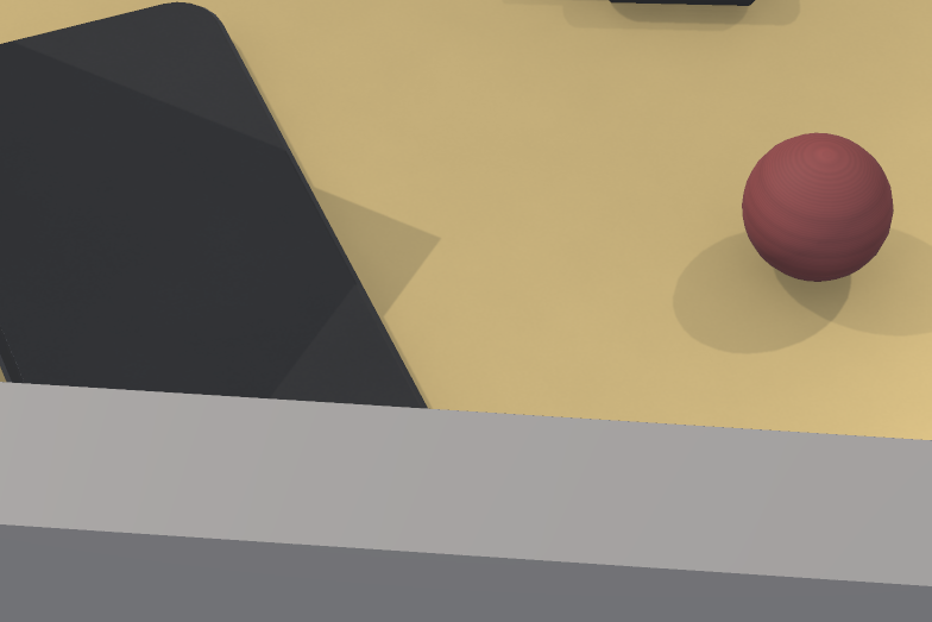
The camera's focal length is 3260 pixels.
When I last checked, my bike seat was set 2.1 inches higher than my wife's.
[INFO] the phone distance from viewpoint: 27.4 inches
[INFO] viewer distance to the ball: 26.3 inches
